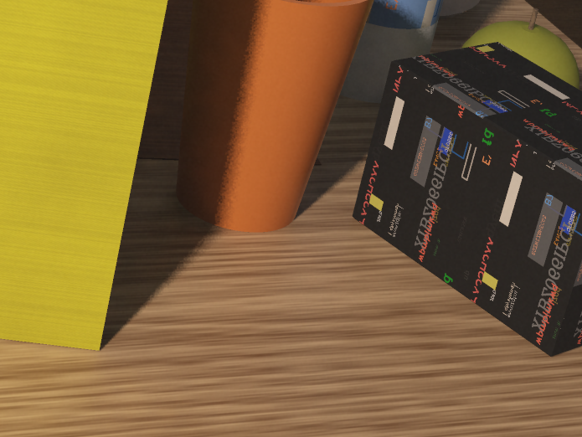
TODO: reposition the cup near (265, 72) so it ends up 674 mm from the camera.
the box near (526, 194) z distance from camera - 792 mm
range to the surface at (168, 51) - 980 mm
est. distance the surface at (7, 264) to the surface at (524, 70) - 255 mm
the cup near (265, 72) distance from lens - 795 mm
